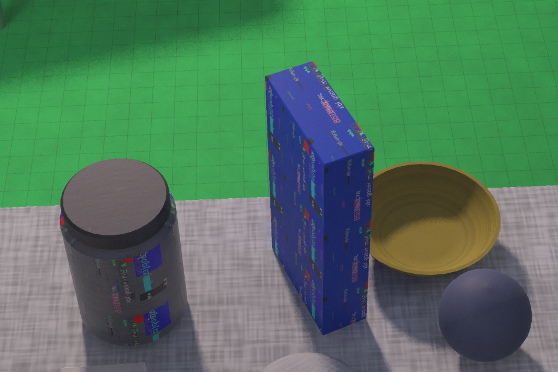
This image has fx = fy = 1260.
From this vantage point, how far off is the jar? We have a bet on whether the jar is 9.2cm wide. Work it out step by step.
Physical span ≈ 7.9 cm
Endpoints: (67, 259), (180, 245)
Span in the image = sqrt((180 - 67)^2 + (259 - 245)^2) = 114 px
Depth = focal length * physical span / span in the image = 1260 * 7.9 / 114 = 87.3 cm
